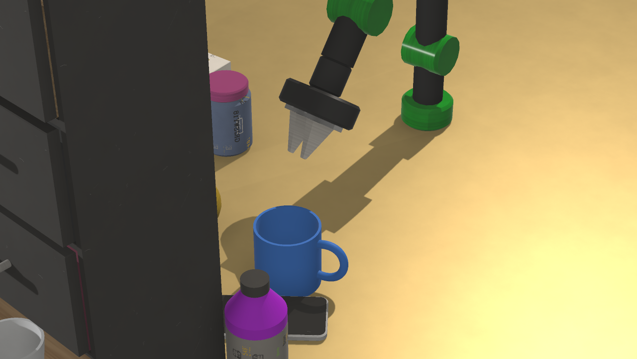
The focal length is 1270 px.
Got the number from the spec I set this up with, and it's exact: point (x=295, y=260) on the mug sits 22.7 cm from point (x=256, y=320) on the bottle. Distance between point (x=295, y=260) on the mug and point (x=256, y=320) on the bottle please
22.7 cm

